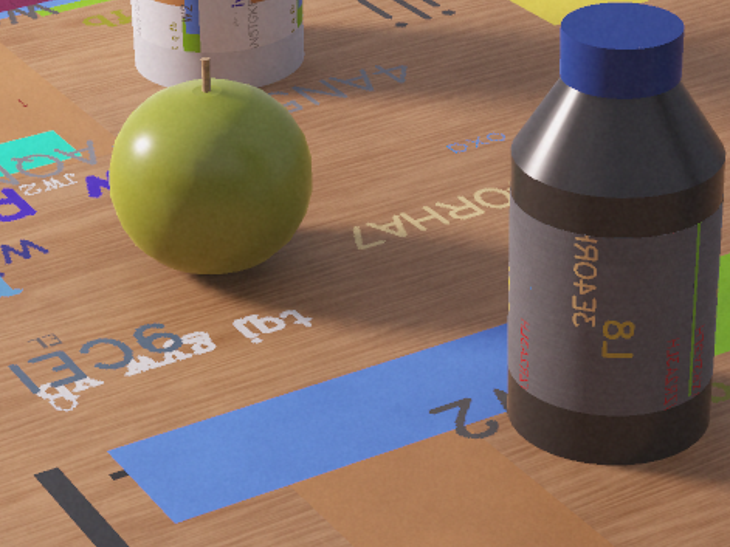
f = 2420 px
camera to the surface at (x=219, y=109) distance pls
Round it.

69 centimetres

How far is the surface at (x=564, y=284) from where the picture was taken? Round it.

61 centimetres

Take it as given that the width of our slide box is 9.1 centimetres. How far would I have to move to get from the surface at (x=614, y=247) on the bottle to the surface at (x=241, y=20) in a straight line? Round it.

26 centimetres

